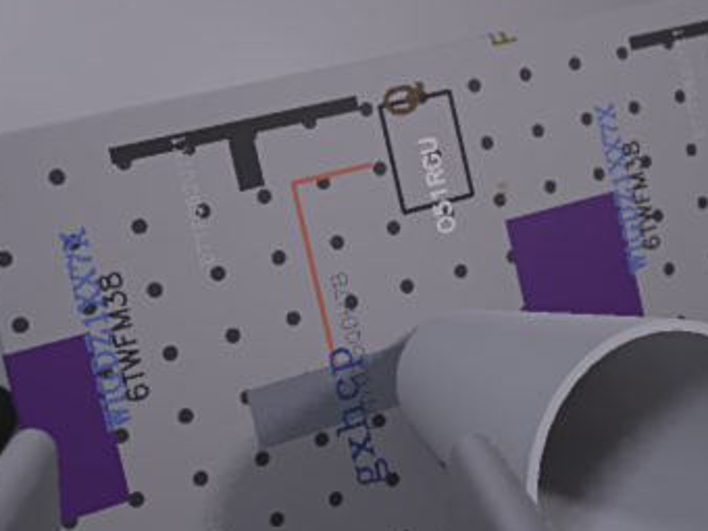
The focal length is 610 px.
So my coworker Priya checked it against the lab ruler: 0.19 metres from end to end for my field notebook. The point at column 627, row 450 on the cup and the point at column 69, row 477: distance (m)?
0.211 metres
